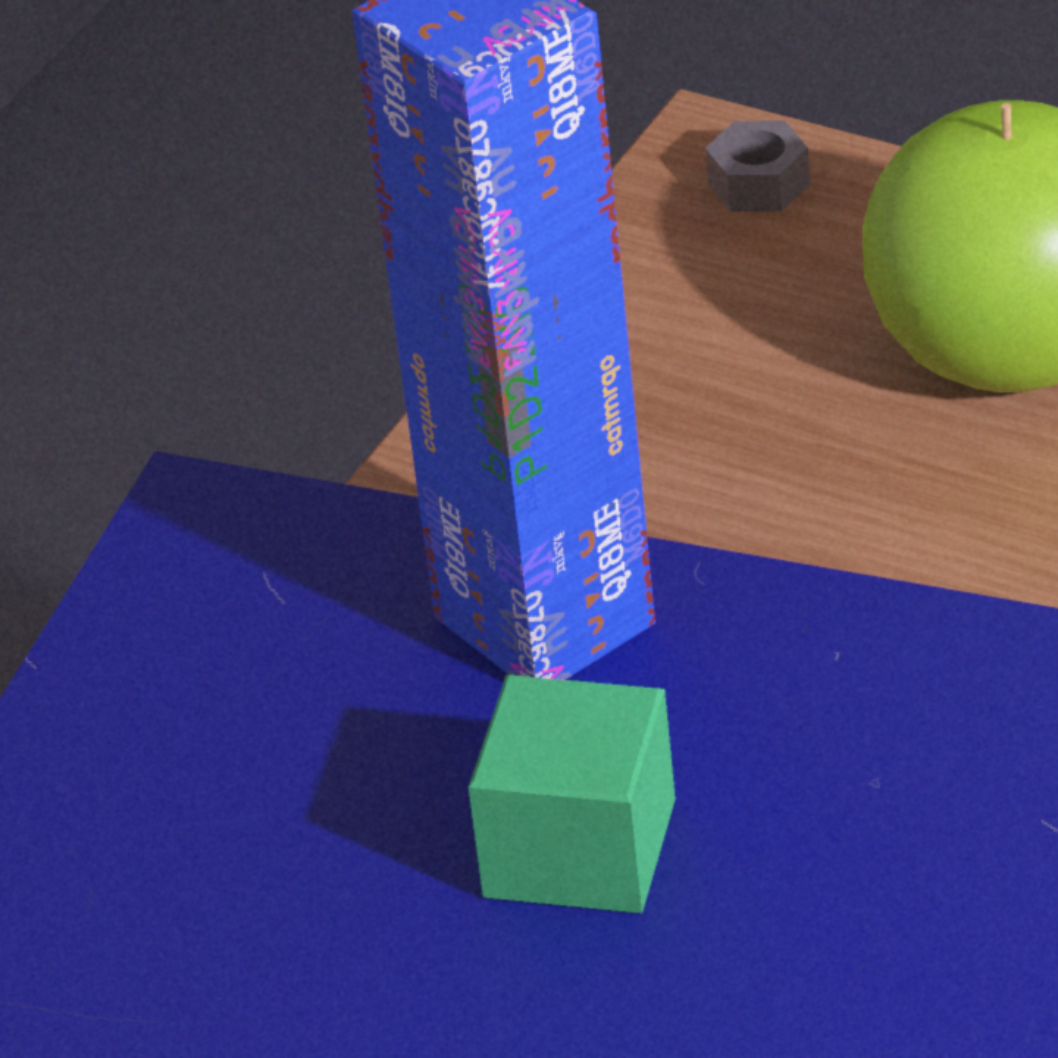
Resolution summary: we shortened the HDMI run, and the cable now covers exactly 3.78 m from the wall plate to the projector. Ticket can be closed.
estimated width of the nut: 0.03 m.
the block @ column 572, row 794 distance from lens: 1.21 m.
